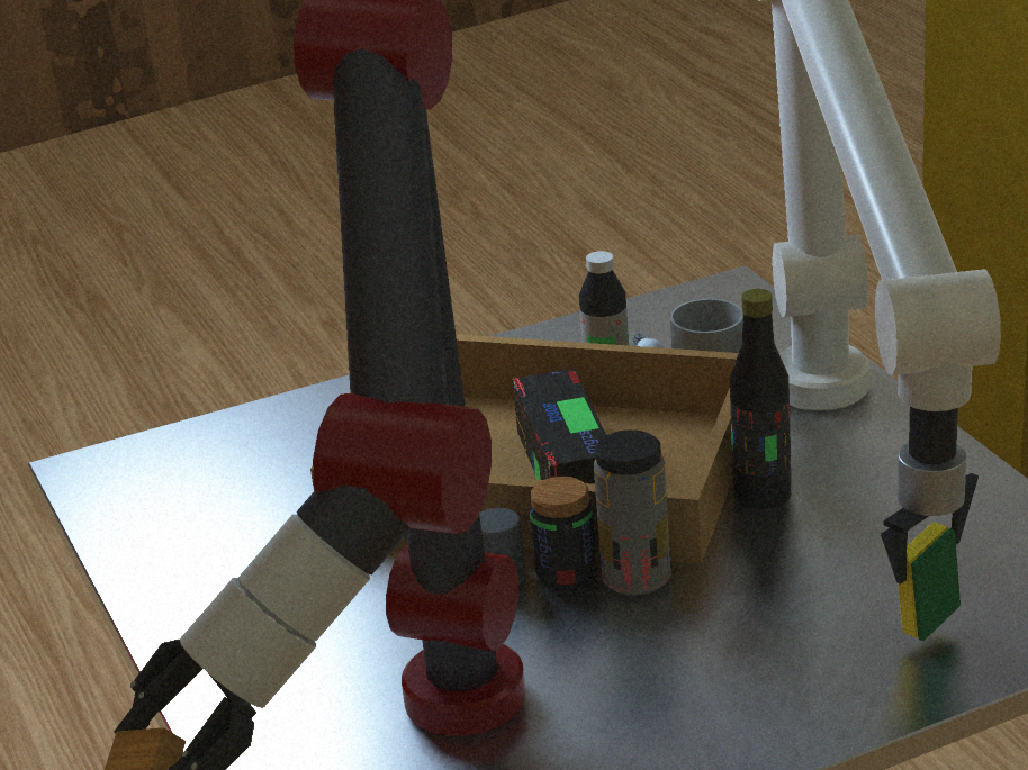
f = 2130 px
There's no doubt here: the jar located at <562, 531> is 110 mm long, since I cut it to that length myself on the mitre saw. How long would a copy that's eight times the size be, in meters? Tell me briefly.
That comes to 0.88 m.

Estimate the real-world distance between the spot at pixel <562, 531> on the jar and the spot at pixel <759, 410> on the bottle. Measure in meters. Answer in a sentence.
The vector from the spot at pixel <562, 531> on the jar to the spot at pixel <759, 410> on the bottle has a length of 0.25 m.

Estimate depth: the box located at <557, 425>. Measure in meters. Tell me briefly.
The box located at <557, 425> sits 2.29 m from the camera.

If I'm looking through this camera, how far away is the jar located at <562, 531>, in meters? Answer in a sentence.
The z-distance from the camera to the jar located at <562, 531> is 2.12 m.

